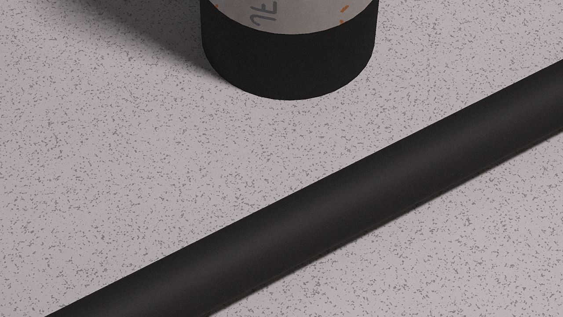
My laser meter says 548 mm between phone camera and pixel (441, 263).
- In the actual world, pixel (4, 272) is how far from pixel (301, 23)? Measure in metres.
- 0.169 meters.
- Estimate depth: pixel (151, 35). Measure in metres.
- 0.629 meters.
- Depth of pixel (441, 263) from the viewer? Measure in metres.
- 0.548 meters.
